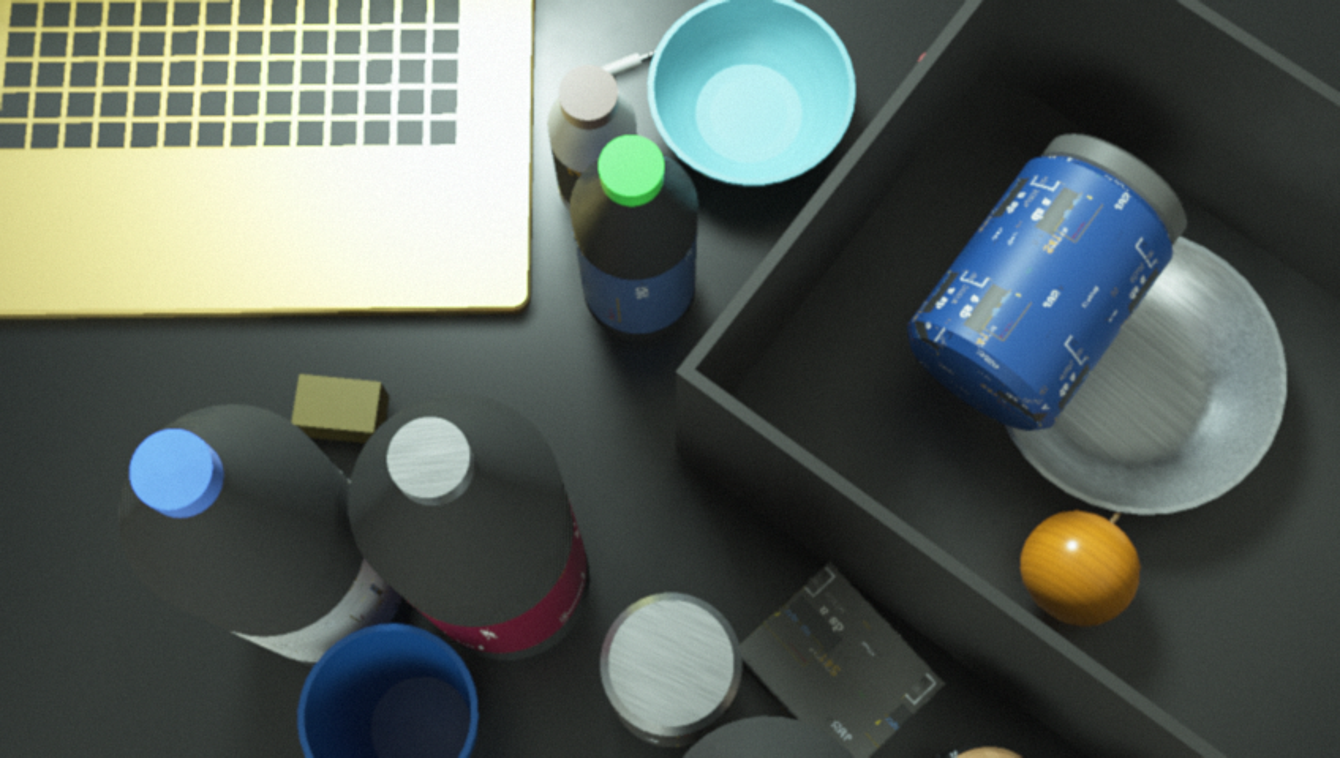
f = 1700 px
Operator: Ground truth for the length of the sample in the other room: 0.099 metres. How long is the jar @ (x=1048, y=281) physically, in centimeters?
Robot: ~14.9 centimeters
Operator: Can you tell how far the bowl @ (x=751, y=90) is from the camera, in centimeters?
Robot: ~99.1 centimeters
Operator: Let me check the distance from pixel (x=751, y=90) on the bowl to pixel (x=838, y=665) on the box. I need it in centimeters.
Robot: ~33.7 centimeters
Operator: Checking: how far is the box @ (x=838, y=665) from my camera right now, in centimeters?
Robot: ~88.1 centimeters
